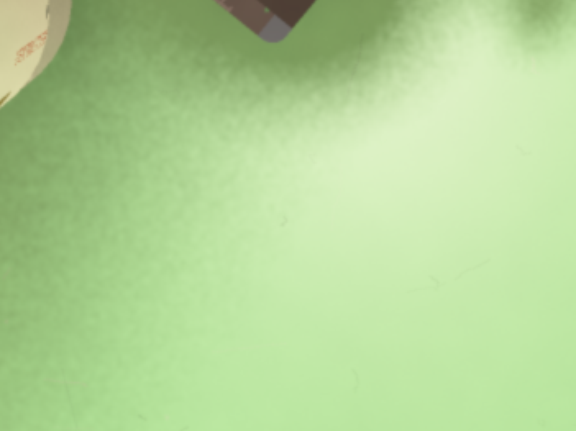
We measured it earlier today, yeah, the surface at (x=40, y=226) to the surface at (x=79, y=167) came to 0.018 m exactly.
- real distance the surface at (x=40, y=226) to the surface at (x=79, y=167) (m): 0.018
